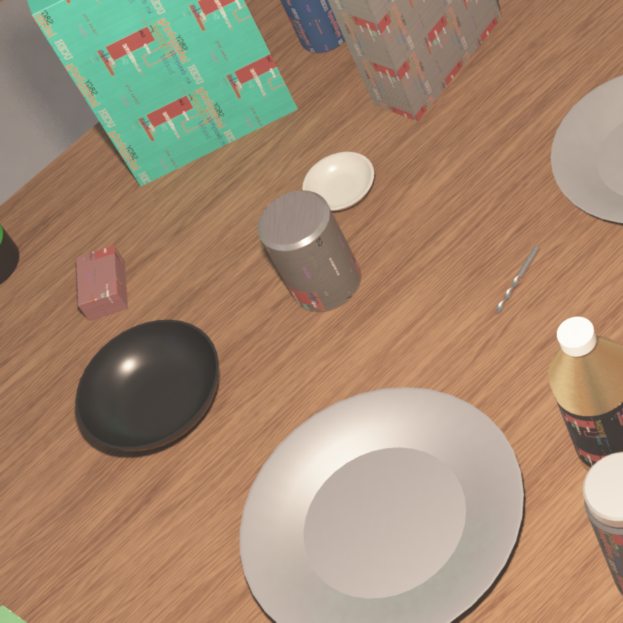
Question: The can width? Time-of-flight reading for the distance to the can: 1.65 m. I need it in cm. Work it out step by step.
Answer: Distance from the camera = 165.0 cm (given)
Opposite edges: (277, 267), (342, 234)
Apparent span = √((342 − 277)² + (267 − 234)²) = 73 px
Focal length ≈ 1660 px
Actual span = distance from the camera × apparent span ÷ focal length = 165.0 × 73 ÷ 1660 = 7.3 cm
